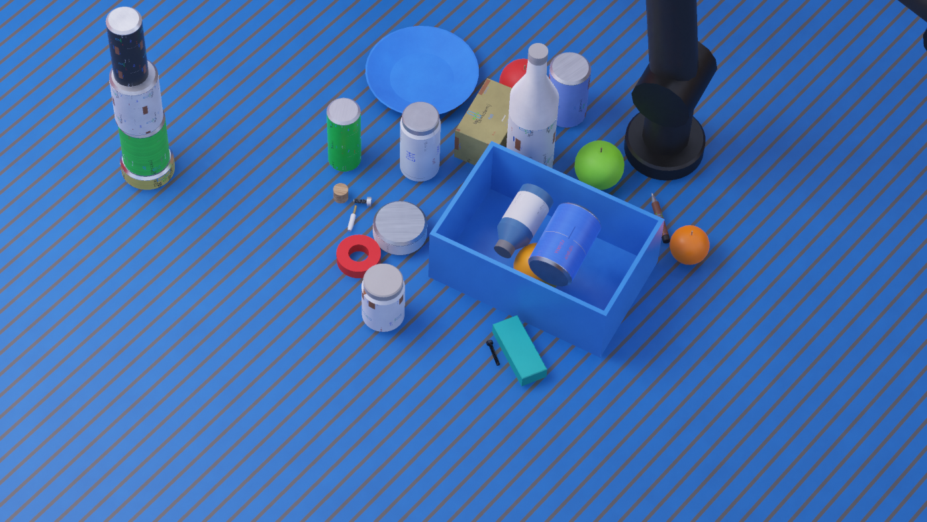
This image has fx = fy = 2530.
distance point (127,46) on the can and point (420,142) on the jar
0.5 metres or so.
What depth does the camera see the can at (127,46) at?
The depth is 3.72 metres.
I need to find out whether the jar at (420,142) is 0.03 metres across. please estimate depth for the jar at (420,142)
About 3.94 metres from the camera.
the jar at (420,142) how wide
Maybe 0.06 metres.
